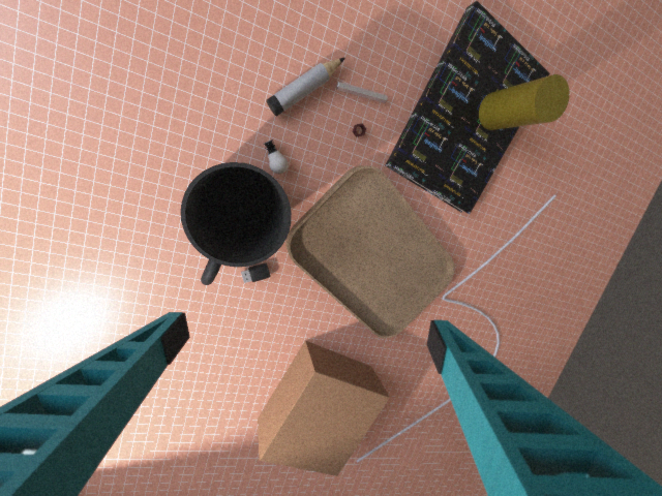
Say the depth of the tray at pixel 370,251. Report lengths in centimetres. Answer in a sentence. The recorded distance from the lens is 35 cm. The camera is 35 centimeters from the tray at pixel 370,251.
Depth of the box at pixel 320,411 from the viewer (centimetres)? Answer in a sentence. The depth is 32.4 centimeters.
